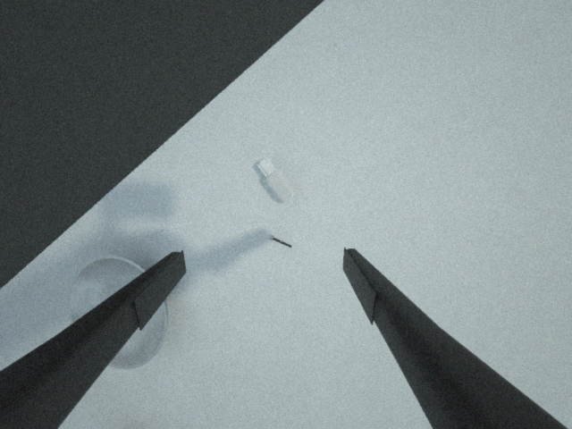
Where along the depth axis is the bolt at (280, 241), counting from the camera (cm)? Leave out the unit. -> 21.6
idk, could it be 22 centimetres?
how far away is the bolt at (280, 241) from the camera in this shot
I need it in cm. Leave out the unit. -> 21.6
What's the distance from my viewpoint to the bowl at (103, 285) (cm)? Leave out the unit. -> 25.4
